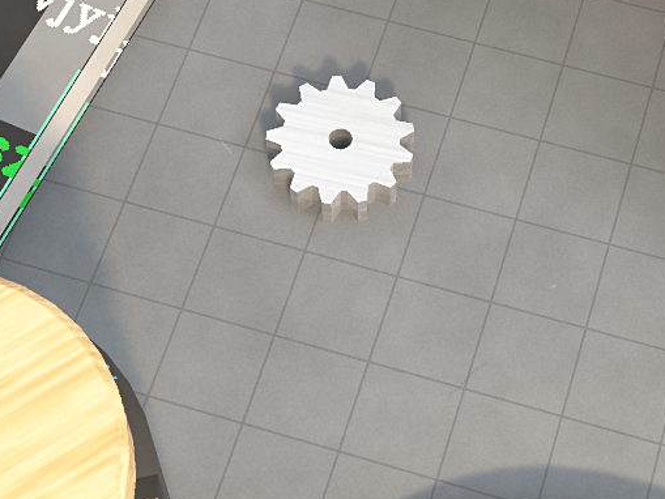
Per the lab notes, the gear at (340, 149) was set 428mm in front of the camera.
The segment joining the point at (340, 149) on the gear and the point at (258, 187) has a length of 22mm.
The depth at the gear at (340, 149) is 428mm.
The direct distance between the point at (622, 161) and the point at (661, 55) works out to 32mm.
